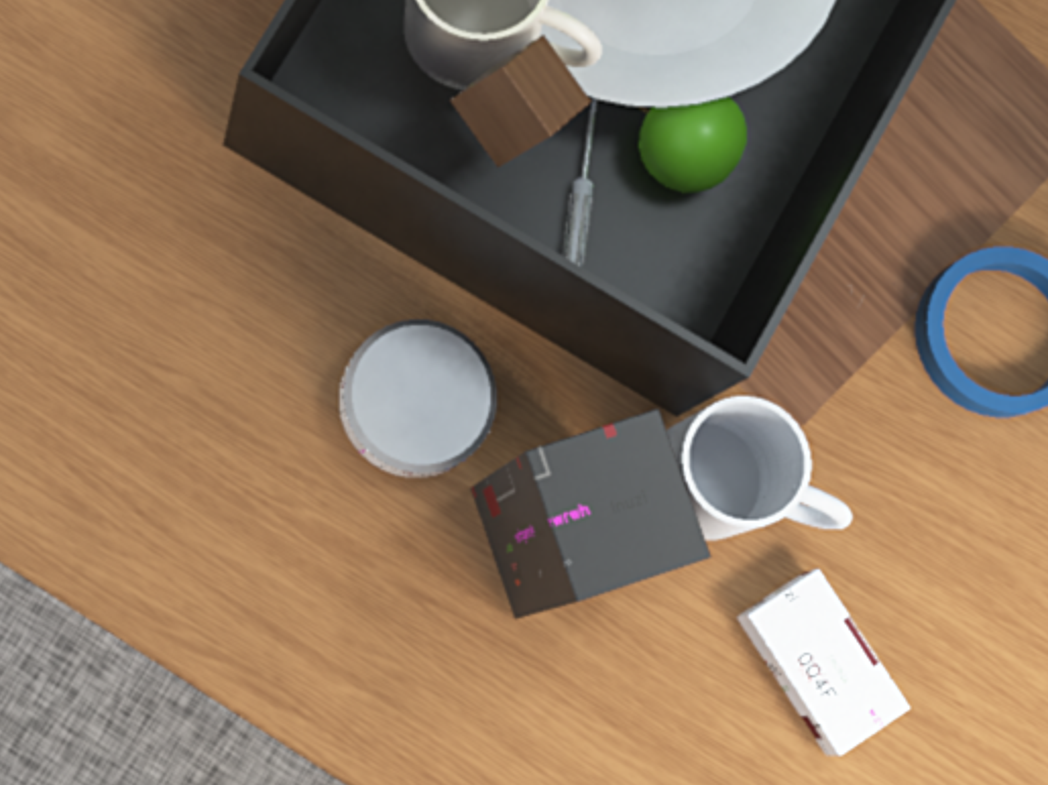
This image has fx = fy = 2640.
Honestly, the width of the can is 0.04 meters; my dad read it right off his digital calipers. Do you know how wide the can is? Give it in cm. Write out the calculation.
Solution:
Physical size ≈ 4.0 cm, as given
Answer: 4.0 cm
